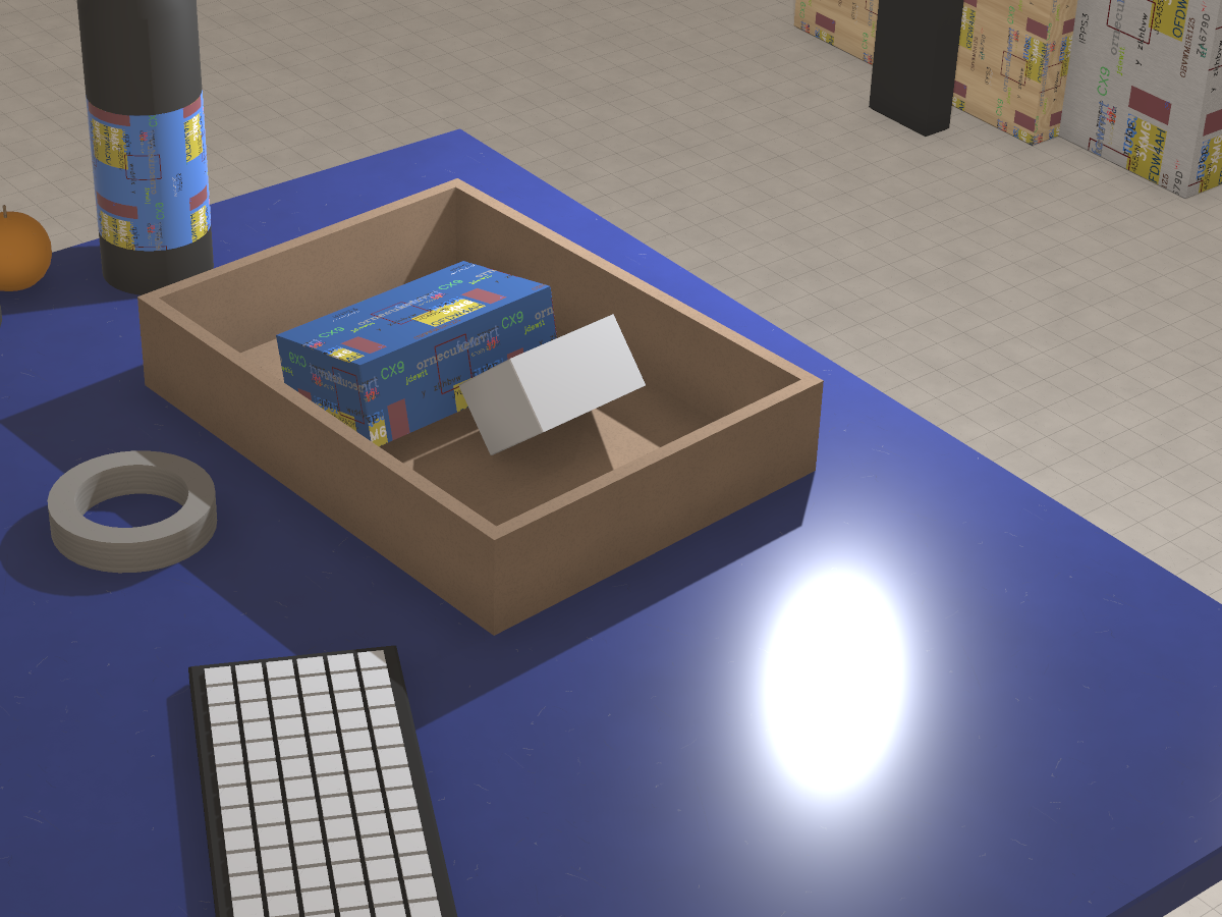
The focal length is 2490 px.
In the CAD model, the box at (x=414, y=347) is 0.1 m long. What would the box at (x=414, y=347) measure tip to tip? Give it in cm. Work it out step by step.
Actual span ≈ 10.0 cm, as given
No estimate is needed, so the answer is 10.0 cm.
